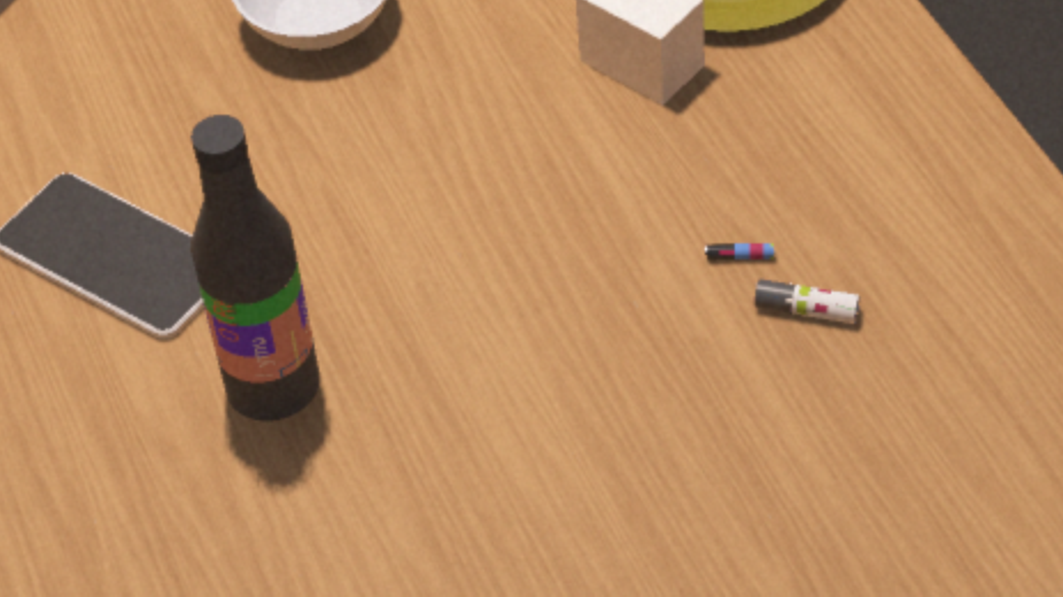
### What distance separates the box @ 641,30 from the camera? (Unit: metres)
About 1.7m

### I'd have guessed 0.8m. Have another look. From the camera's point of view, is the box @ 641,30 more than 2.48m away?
Nope

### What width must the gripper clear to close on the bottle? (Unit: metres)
About 0.06m

